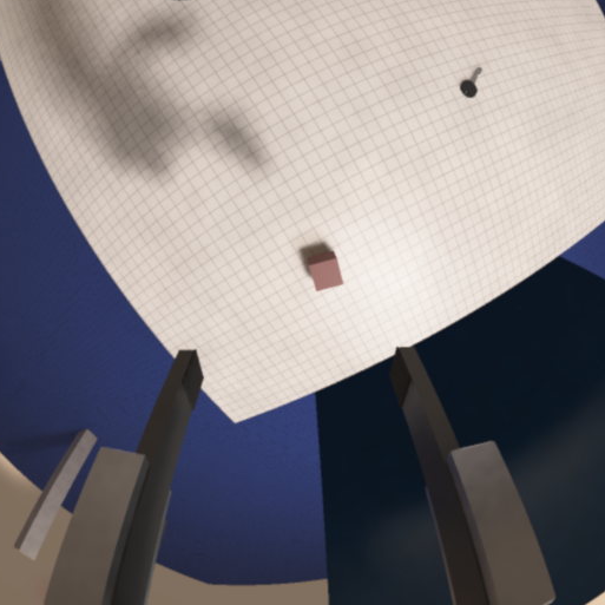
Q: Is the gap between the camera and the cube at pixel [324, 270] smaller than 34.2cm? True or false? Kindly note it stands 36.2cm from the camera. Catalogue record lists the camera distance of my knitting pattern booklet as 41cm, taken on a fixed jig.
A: False.
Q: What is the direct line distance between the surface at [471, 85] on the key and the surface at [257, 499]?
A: It comes to 271.2cm.
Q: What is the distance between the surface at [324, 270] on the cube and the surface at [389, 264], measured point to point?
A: 10cm
